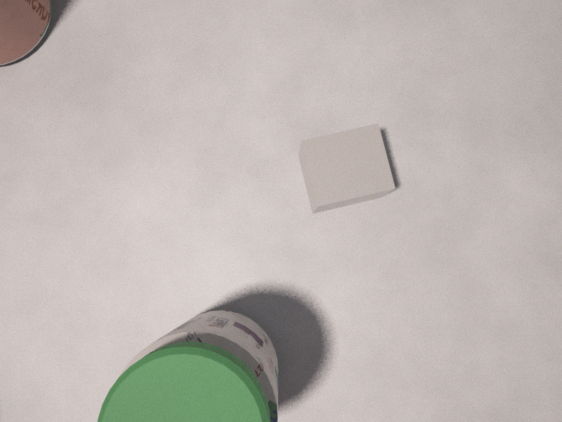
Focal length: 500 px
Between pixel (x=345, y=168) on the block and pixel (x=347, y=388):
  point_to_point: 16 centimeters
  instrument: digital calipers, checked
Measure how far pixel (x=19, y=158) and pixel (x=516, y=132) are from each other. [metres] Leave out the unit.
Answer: 0.381
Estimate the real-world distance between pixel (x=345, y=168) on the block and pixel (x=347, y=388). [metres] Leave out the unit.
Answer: 0.16
